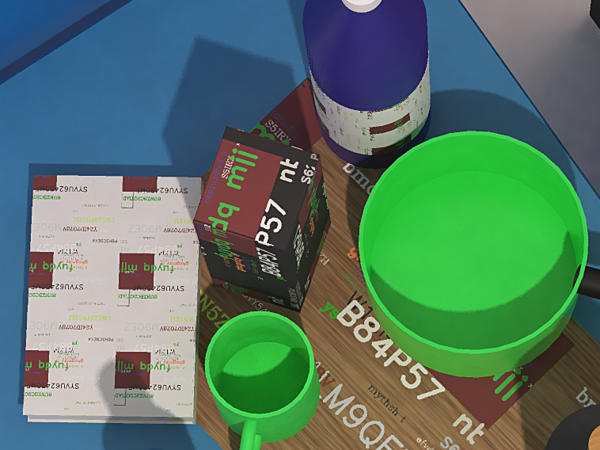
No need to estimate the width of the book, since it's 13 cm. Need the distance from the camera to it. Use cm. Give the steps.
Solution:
True size = 13.0 cm (given)
Endpoints: (28, 296), (200, 302)
Size in the image = sqrt((200 - 28)**2 + (302 - 296)**2) = 172 px
Focal length ~ 3300 px
Depth = focal length * true size / size in the image = 3300 * 13.0 / 172 = 249.4 cm
